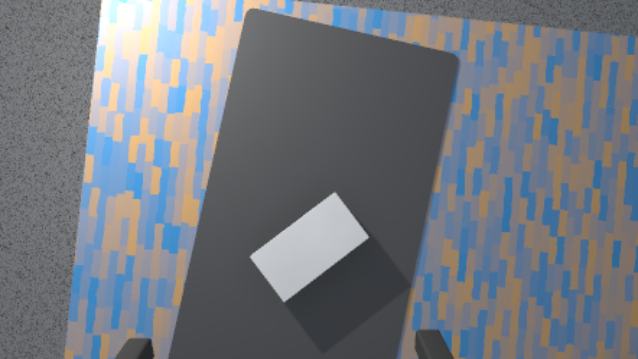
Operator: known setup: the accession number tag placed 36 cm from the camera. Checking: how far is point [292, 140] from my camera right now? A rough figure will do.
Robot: 42 cm
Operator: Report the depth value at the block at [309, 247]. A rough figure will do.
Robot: 38 cm
